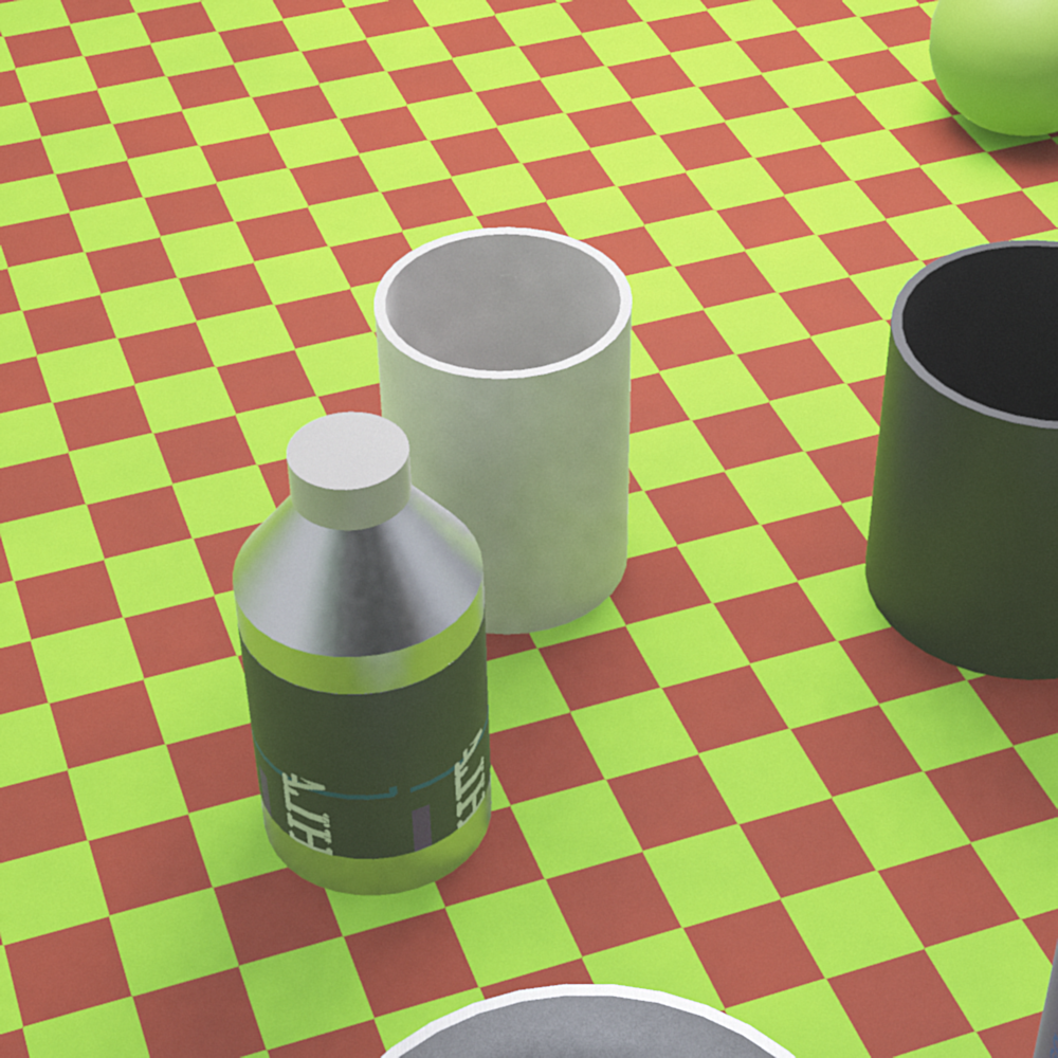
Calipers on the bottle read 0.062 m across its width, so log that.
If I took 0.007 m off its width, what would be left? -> 0.055 m
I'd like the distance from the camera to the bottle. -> 0.576 m
